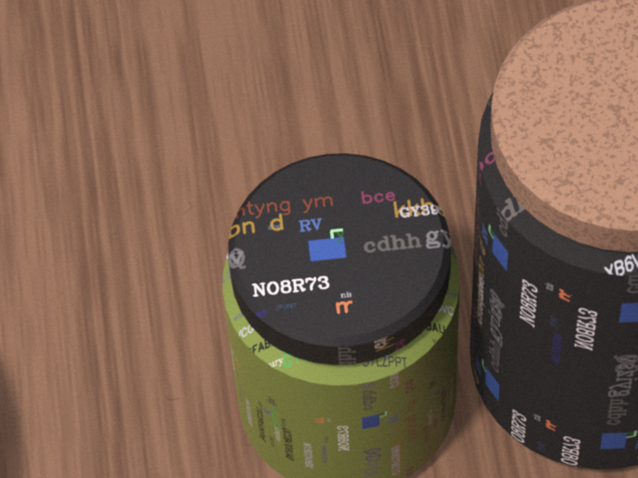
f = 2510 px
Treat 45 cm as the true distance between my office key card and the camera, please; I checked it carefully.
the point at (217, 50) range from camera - 84.8 cm
